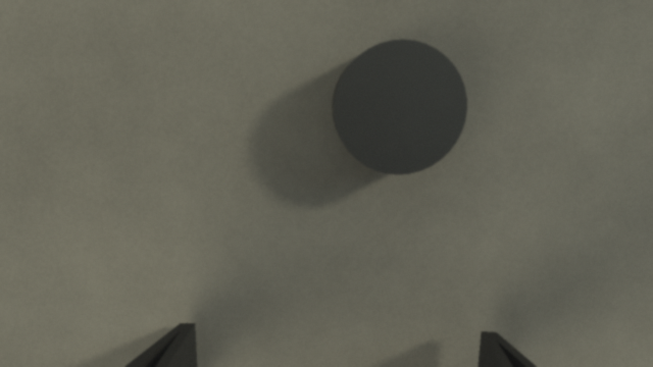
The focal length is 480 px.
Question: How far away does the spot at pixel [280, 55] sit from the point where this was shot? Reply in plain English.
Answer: Measured from the camera, the spot at pixel [280, 55] is 10.9 cm away.

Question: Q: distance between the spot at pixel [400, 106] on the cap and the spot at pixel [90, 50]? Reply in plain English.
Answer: Straight-line distance, the spot at pixel [400, 106] on the cap to the spot at pixel [90, 50]: 7.1 cm.

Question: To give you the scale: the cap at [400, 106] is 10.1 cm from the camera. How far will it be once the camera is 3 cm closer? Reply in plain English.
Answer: Going by the figure you gave, it's 7.1 cm.

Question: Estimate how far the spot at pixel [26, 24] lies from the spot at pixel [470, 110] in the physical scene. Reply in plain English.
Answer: Measured in 3D, the distance from the spot at pixel [470, 110] to the spot at pixel [26, 24] is 10.4 cm.

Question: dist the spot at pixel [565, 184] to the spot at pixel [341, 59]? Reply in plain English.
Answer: As the crow flies, the spot at pixel [565, 184] to the spot at pixel [341, 59] is 6.3 cm.

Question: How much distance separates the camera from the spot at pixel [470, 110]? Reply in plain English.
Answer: The camera is separated from the spot at pixel [470, 110] by 11.3 cm.

